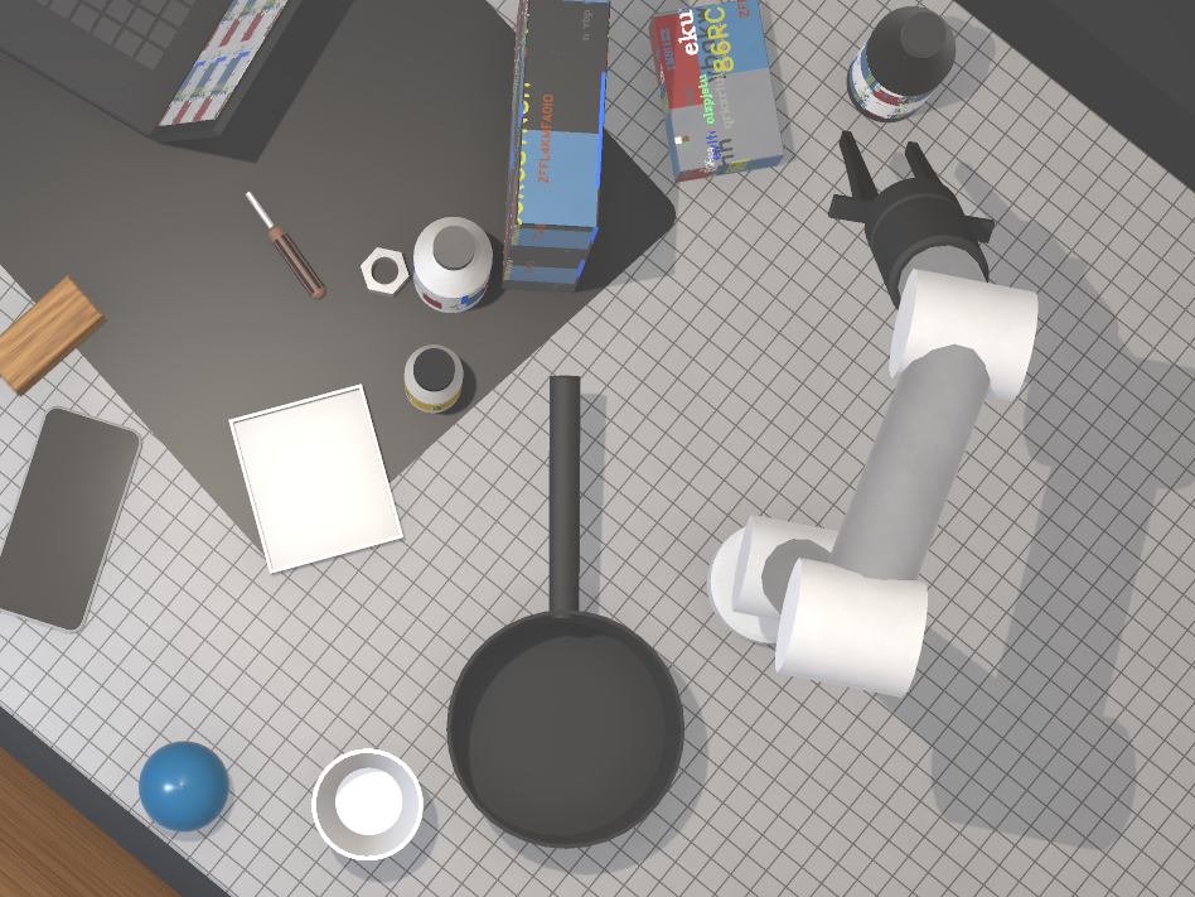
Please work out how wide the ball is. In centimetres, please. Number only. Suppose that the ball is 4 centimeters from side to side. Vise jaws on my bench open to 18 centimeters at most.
4

